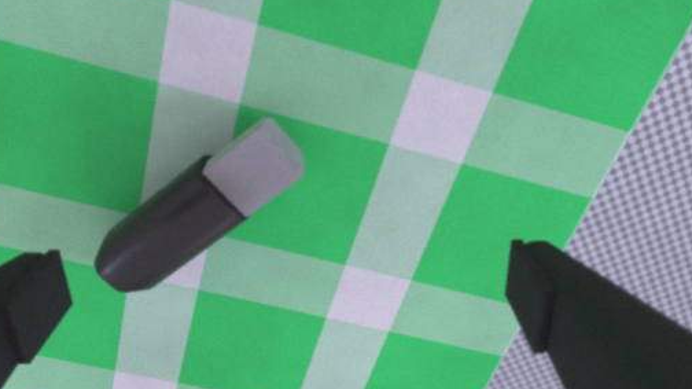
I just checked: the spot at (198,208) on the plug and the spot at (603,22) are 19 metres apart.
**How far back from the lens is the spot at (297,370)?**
0.16 metres

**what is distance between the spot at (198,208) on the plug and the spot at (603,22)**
I think there's been a mix-up: it looks like 0.093 metres, not 19 metres.

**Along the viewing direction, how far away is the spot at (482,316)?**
0.152 metres

